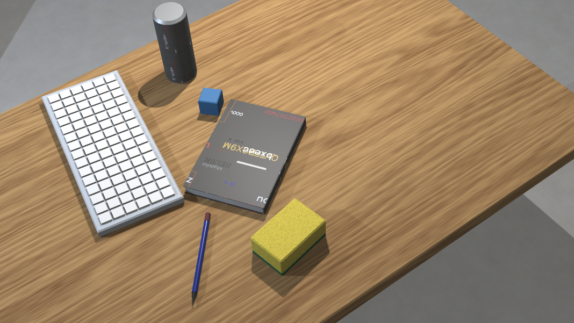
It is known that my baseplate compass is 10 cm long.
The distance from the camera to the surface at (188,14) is 245 cm.
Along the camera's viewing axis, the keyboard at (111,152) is 115 cm out.
